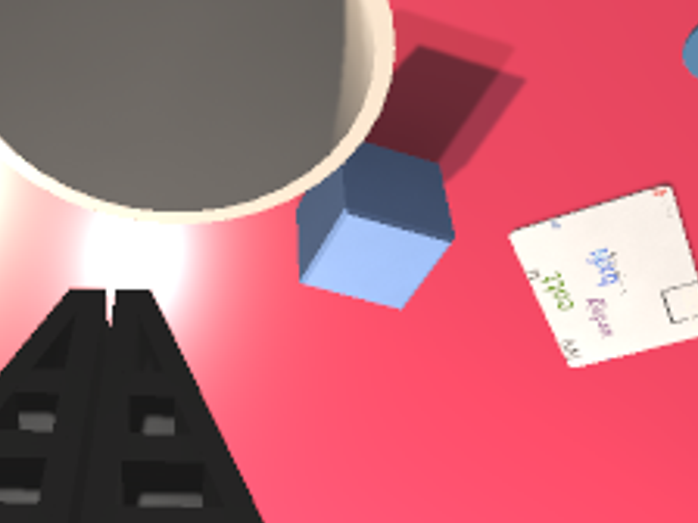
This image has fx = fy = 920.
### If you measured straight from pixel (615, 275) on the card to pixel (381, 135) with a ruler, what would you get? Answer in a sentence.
As the crow flies, pixel (615, 275) on the card to pixel (381, 135) is 0.11 meters.

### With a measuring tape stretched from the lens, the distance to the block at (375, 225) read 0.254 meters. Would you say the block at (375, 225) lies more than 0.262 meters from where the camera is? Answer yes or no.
No.

